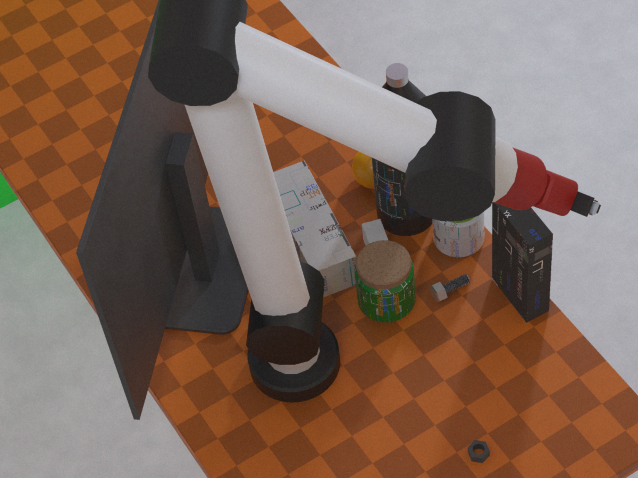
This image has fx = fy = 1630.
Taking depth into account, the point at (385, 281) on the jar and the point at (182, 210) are 0.29 m apart.
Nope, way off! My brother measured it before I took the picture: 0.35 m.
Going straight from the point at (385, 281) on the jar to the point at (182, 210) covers 0.35 m.
